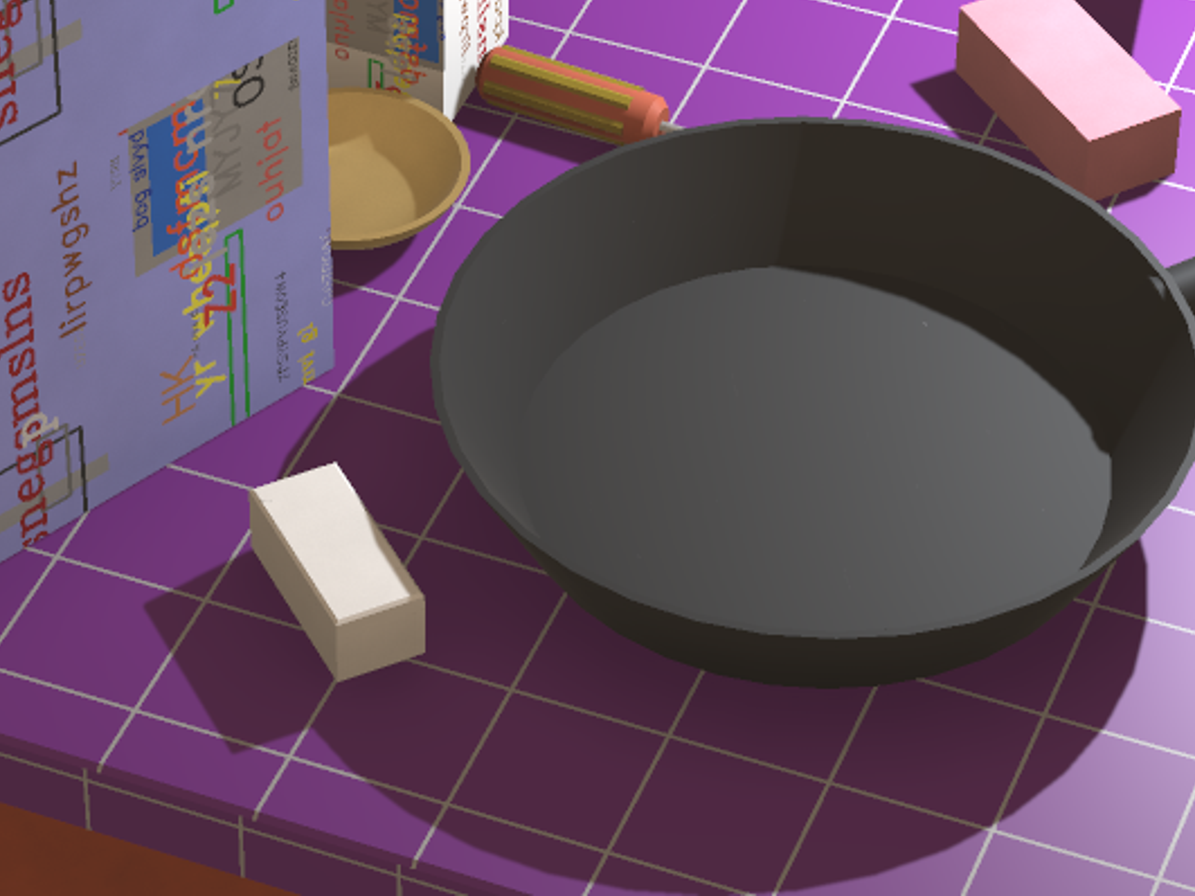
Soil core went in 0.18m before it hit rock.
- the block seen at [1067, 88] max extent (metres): 0.09
